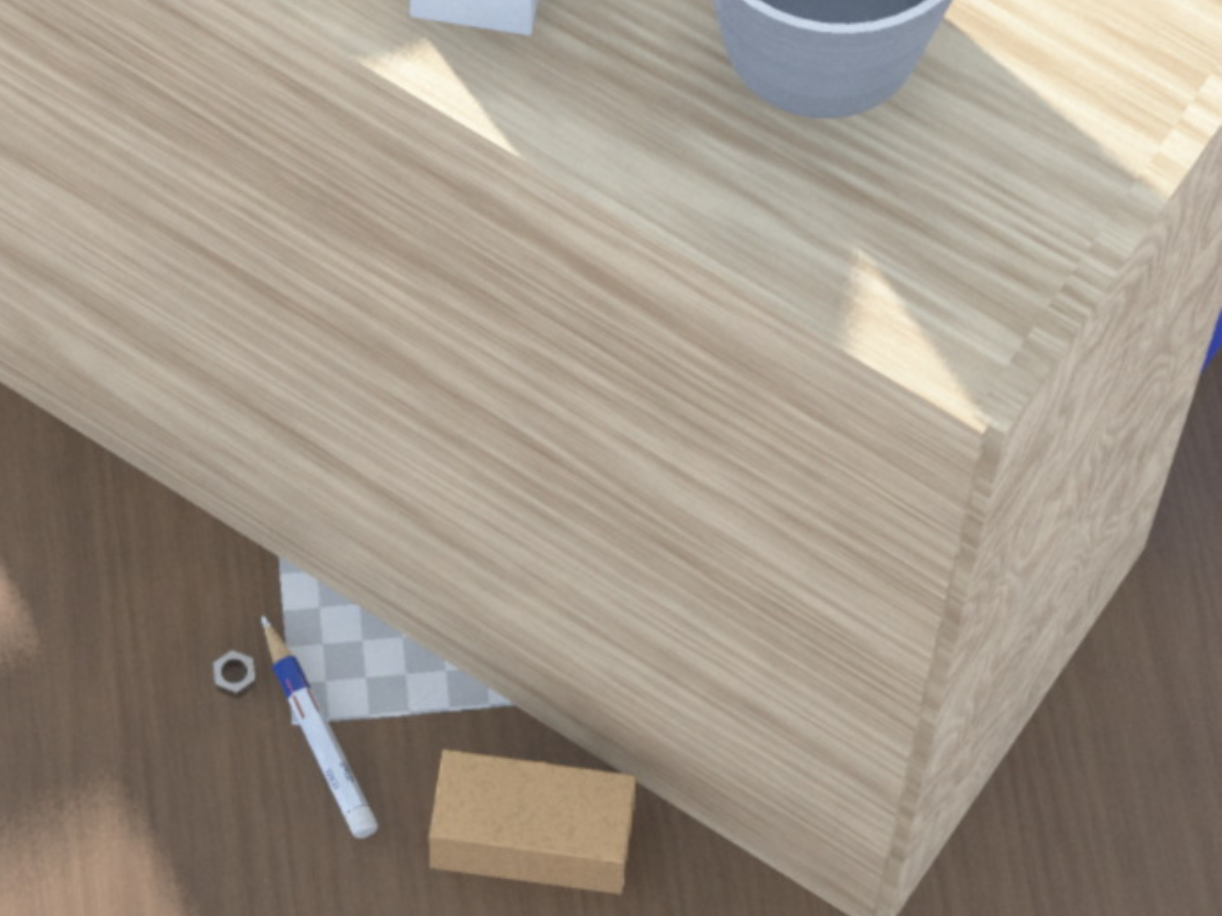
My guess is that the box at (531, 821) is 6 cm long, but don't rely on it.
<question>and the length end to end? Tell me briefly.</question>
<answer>Roughly 8 cm at its longest.</answer>
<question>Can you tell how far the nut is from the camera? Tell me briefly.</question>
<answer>The nut sits about 188 cm away.</answer>
